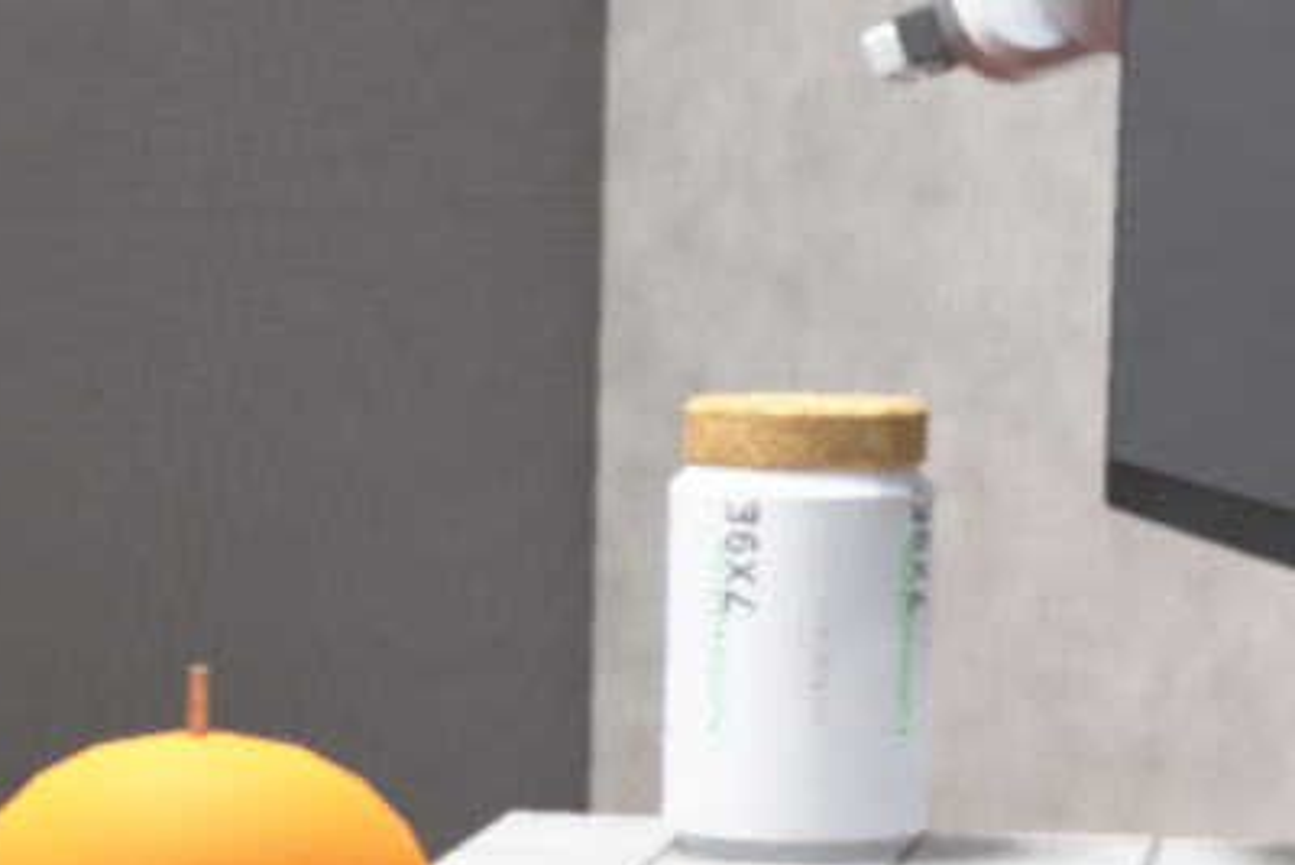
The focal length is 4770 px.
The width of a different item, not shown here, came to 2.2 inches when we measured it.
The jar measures 2.3 inches across.
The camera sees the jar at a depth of 42.4 inches.
